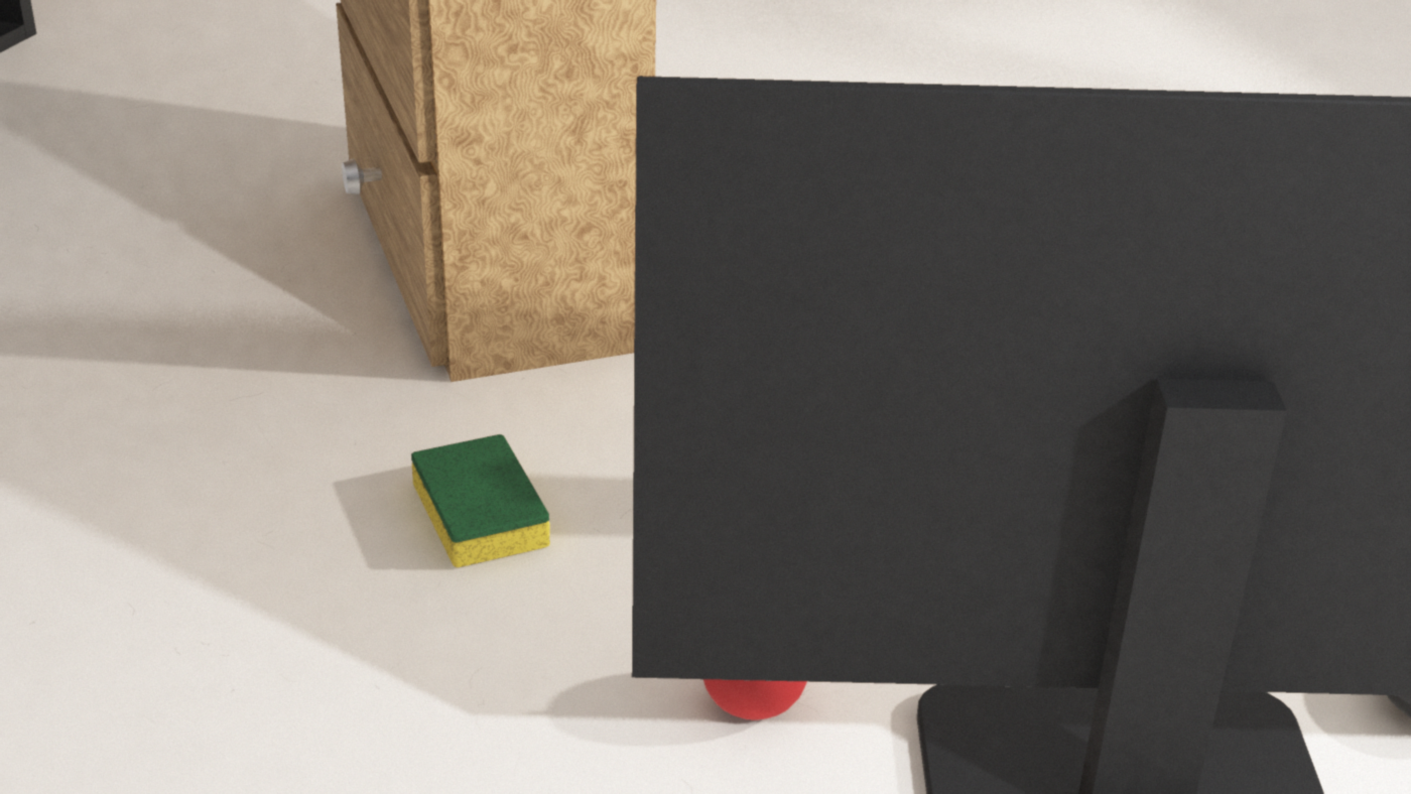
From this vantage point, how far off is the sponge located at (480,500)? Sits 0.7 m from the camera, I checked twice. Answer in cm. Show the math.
Depth = 70.0 cm, as given
There's nothing to calculate: the depth is 70.0 cm.
